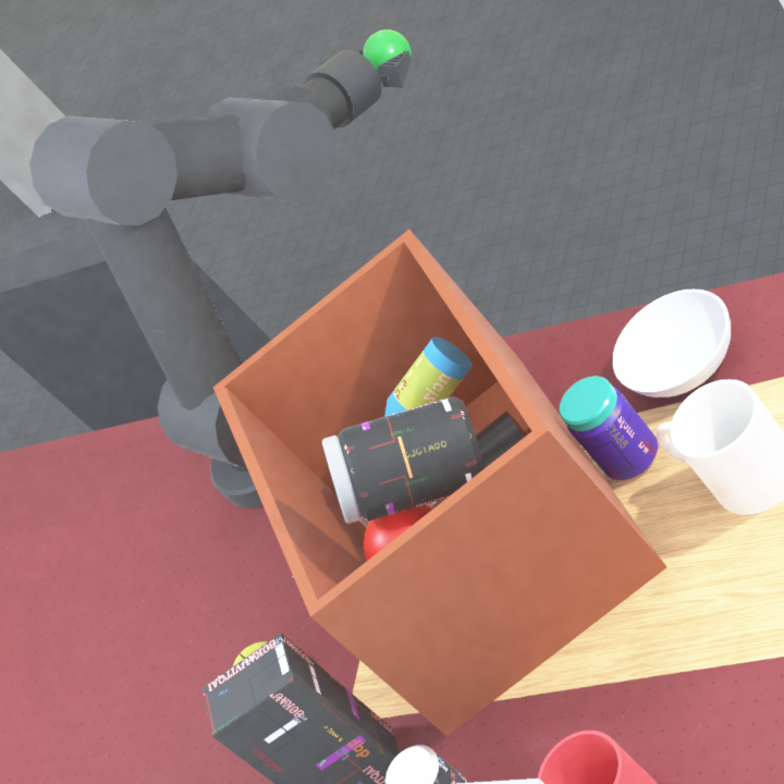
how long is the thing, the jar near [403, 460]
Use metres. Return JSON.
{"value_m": 0.13}

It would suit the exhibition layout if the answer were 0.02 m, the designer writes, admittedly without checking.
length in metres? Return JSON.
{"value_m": 0.13}

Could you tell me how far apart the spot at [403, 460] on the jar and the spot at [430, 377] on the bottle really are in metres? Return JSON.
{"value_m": 0.18}

